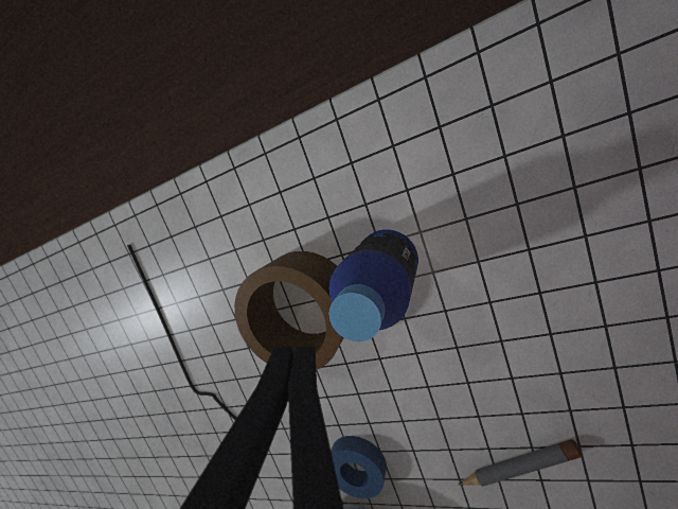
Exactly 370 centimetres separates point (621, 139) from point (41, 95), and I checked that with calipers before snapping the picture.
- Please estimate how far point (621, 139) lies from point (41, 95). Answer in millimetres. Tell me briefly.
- I get 3700 mm.
